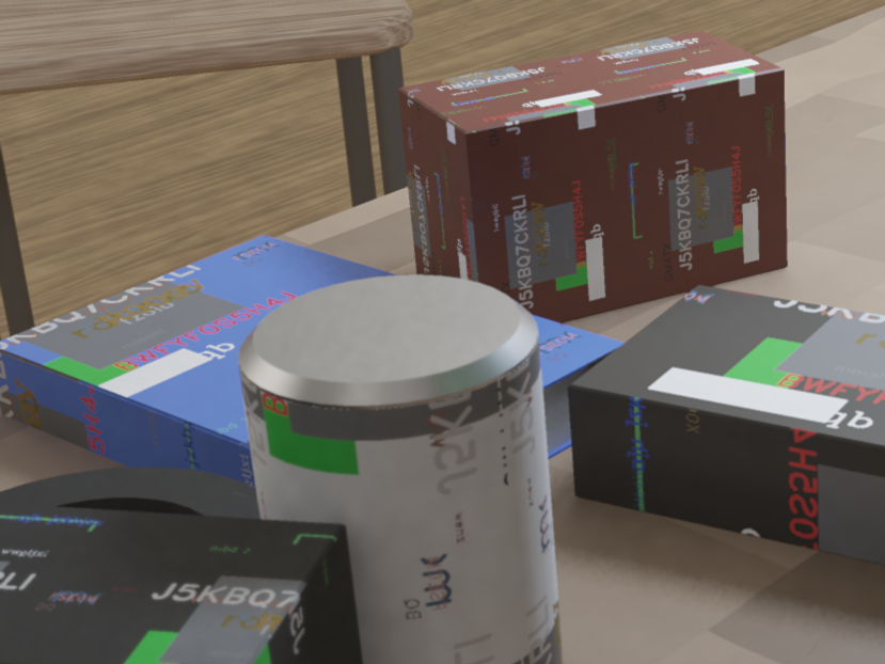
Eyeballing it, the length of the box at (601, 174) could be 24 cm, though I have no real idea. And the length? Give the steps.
Depth ≈ 81.2 cm
Endpoints: (411, 218), (785, 147)
Span in the image = √((785 - 411)² + (218 - 147)²) = 381 px
Focal length ≈ 2120 px
True span = depth × span in the image / focal length = 81.2 × 381 / 2120 = 14.6 cm
